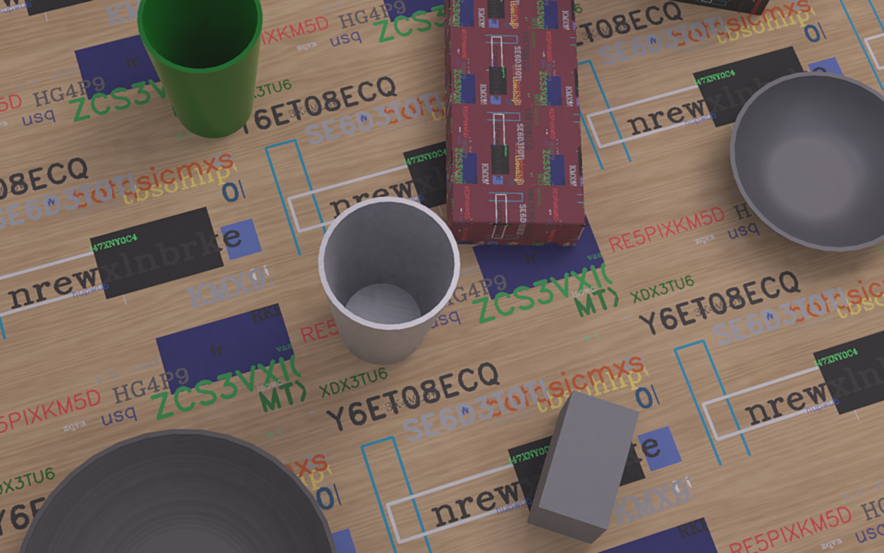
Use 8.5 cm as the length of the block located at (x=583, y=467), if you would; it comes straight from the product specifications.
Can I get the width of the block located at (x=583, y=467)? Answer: about 4.6 cm
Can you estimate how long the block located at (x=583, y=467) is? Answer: 8.5 cm
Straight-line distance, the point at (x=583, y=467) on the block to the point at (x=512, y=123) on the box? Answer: about 23.2 cm
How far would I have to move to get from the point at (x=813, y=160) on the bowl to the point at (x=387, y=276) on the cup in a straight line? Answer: about 30.6 cm
